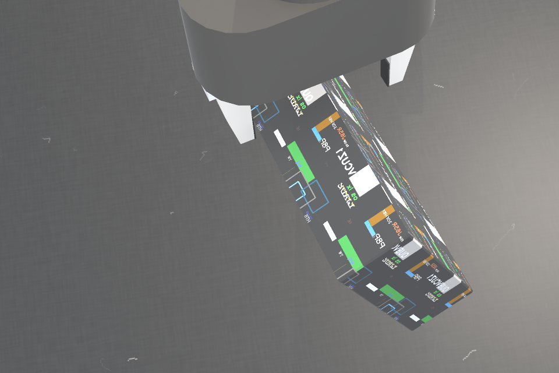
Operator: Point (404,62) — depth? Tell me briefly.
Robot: About 0.525 meters.
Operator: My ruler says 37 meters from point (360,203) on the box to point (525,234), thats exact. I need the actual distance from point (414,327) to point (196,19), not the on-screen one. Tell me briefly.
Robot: Straight line: 0.195 meters.
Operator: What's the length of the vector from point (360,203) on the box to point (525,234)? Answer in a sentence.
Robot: 37 meters can't be right. It looks like about 0.268 meters.
